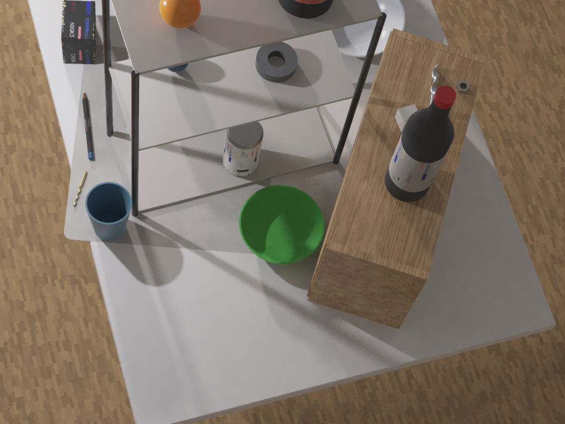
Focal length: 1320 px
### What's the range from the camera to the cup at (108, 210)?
7.8 ft.

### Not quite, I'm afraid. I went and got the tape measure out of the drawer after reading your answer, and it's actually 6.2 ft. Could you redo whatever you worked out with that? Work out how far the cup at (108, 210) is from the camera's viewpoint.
6.2 ft.

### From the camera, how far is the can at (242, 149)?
6.1 ft.

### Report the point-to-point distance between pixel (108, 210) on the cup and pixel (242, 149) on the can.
0.7 ft.

